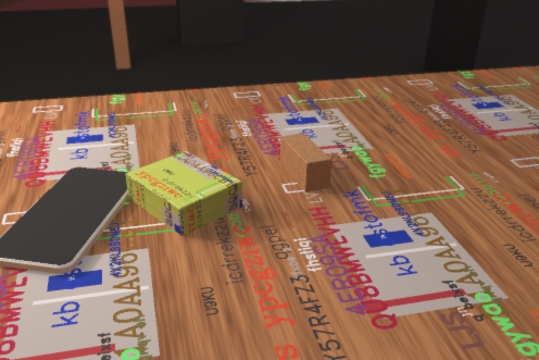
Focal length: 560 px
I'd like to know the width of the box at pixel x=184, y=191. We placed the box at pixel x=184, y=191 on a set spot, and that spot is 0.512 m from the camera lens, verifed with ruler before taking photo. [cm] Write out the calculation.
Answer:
Depth ≈ 51.2 cm (as stated)
Edge pixels: (143, 208), (230, 176)
Apparent size = √((230 − 143)² + (208 − 176)²) = 93 px
True size = depth × apparent size / focal length = 51.2 × 93 / 560 = 8.5 cm
